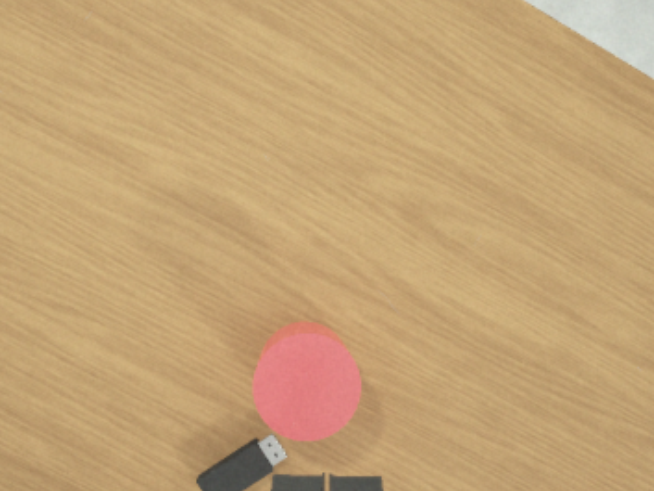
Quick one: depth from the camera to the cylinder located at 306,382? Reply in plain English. 8.9 inches.
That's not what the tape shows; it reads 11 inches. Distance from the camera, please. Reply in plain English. The depth is 11 inches.
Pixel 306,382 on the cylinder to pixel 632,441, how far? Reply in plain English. Straight line: 9.3 inches.
